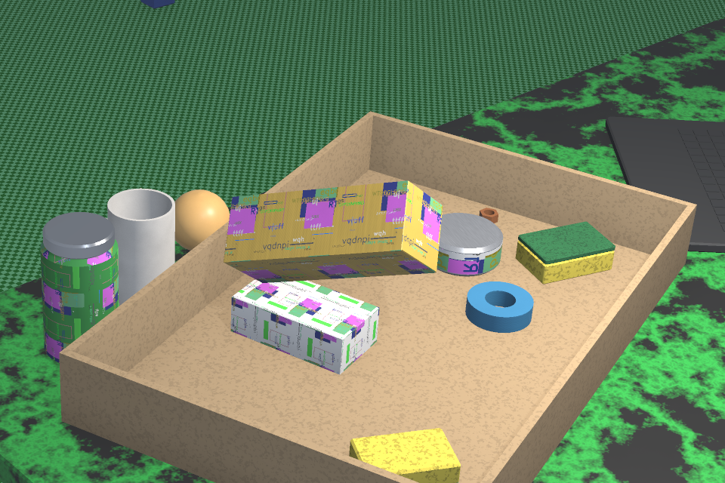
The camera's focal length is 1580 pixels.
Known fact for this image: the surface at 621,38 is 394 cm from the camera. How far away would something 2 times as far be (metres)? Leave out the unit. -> 7.88
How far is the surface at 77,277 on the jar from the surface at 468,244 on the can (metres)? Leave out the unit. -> 0.44
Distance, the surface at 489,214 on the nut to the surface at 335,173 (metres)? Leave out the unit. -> 0.18
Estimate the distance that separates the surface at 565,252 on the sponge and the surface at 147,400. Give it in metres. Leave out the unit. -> 0.53
